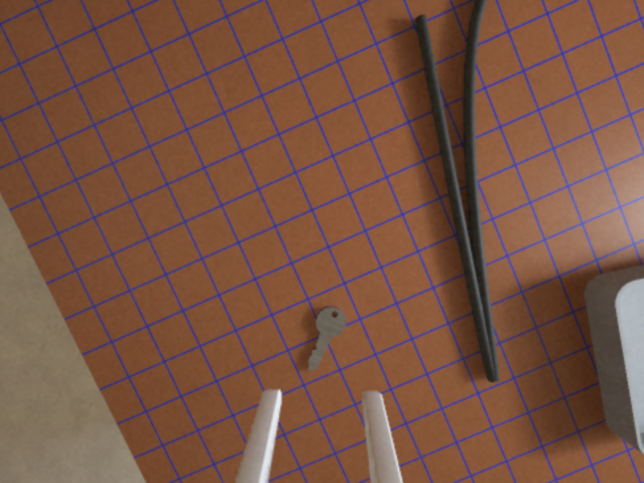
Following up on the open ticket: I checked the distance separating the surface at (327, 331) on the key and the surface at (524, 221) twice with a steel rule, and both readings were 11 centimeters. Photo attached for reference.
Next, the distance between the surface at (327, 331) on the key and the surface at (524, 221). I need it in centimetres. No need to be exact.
11 centimeters
